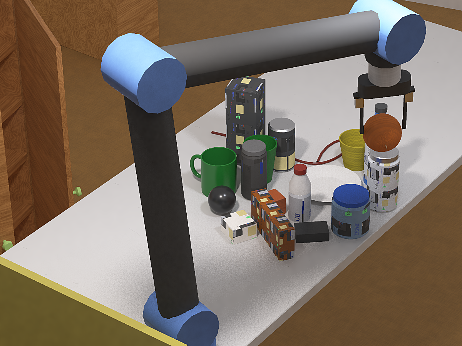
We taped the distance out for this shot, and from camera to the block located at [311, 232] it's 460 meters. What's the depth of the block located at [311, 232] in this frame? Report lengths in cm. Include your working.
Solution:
460 meters can't be right, so I'll go by the picture.
Actual size ≈ 7.9 cm
Opposite edges: (294, 233), (328, 230)
Size in the image = sqrt((328 - 294)^2 + (233 - 230)^2) = 34 px
Focal length ≈ 1540 px
Distance = focal length * actual size / size in the image = 1540 * 7.9 / 34 = 357.8 cm
